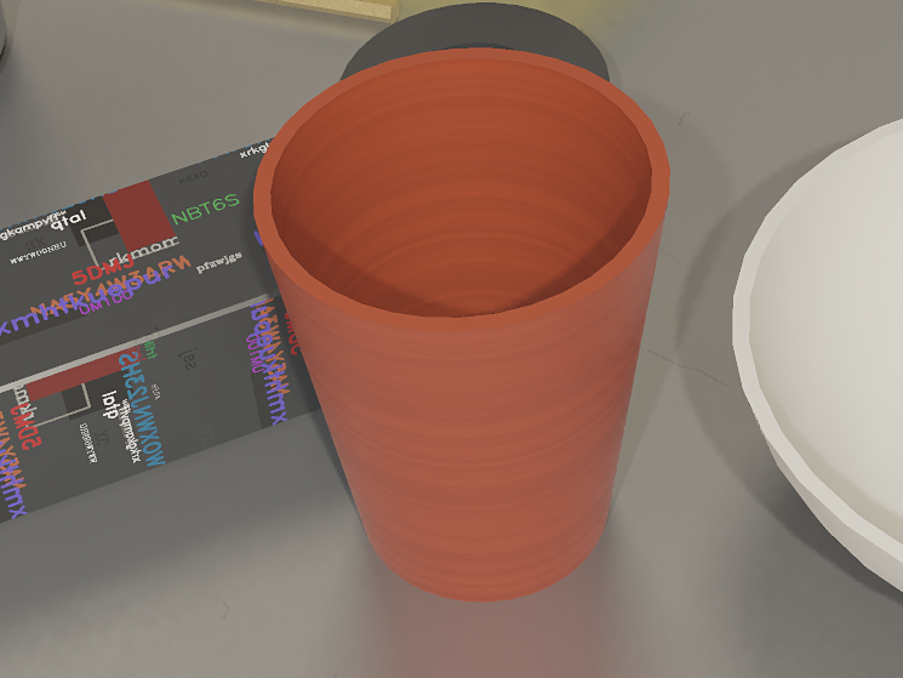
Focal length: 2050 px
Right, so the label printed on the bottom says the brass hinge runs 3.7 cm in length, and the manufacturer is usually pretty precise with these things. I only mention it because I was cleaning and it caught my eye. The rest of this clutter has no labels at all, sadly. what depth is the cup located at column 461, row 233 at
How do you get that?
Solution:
Physical span ≈ 10.2 cm
Edge pixels: (389, 568), (488, 49)
Apparent span = √((488 − 389)² + (568 − 49)²) = 528 px
Distance from the camera = focal length × physical span / apparent span = 2050 × 10.2 / 528 = 39.6 cm
